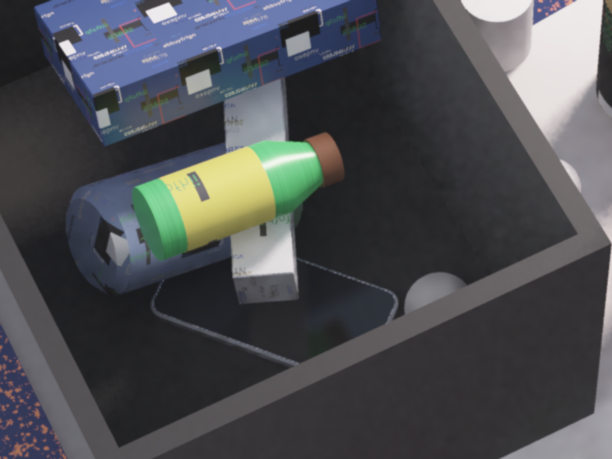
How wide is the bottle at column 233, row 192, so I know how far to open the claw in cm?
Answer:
about 4cm
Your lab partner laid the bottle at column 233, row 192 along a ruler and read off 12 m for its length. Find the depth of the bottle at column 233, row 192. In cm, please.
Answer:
about 150cm
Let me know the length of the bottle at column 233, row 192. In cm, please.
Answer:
It looks closer to 12cm, so I'd double-check that 12 m.
